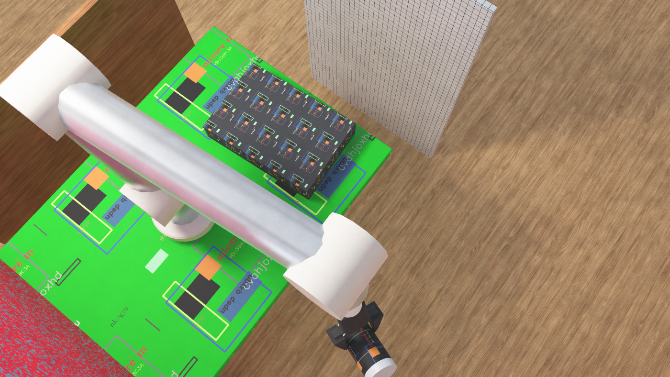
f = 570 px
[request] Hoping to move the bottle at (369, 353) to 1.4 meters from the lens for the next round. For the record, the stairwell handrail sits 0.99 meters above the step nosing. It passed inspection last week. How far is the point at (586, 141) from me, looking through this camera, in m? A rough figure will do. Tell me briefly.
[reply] Maybe 2.15 meters.
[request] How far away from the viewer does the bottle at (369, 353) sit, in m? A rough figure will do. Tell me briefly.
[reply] I'd say 1.01 meters.
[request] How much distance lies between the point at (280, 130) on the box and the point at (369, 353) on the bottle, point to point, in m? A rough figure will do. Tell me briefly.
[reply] Roughly 0.53 meters.
